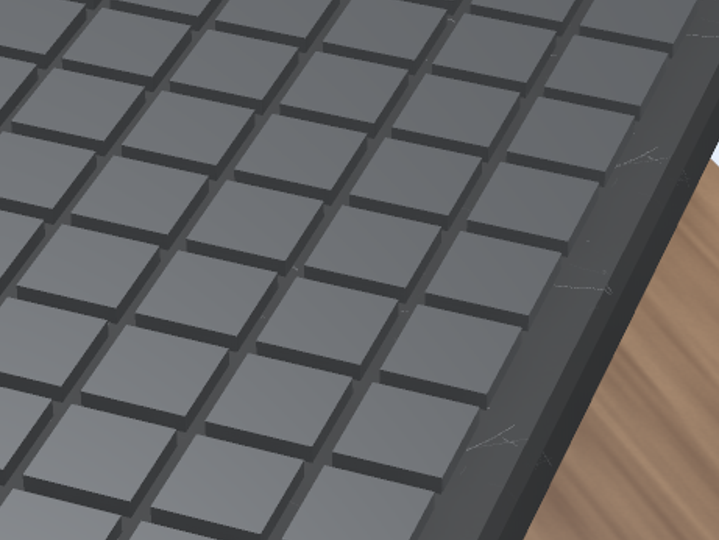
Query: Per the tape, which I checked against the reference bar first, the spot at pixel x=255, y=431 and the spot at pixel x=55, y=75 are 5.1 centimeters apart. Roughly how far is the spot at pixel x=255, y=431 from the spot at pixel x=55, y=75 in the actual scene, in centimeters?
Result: 5.1
